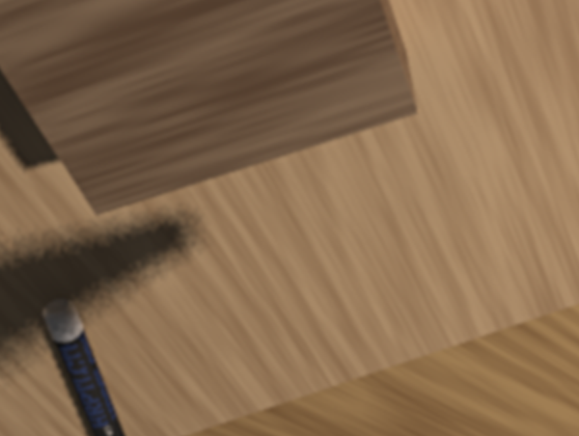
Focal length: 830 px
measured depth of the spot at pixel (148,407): 22 cm
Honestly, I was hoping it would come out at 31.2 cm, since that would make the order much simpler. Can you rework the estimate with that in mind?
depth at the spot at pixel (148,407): 22 cm
